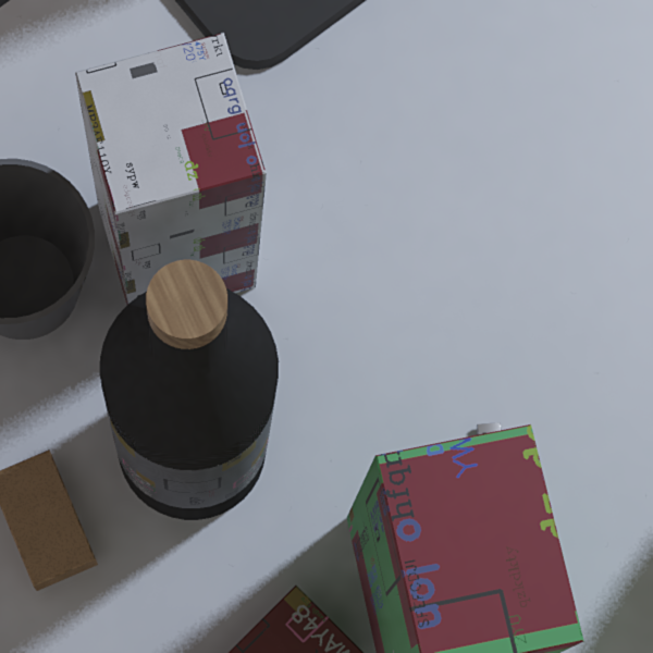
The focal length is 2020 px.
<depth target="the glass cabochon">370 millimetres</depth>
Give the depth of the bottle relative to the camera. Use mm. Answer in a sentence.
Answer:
The camera sees the bottle at a depth of 810 millimetres.
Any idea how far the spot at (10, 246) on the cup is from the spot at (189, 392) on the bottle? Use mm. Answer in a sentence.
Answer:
The Euclidean distance from the spot at (10, 246) on the cup to the spot at (189, 392) on the bottle measures 274 millimetres.
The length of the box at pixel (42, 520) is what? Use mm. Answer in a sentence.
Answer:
The true length of the box at pixel (42, 520), not its pixel size, is 62 millimetres.
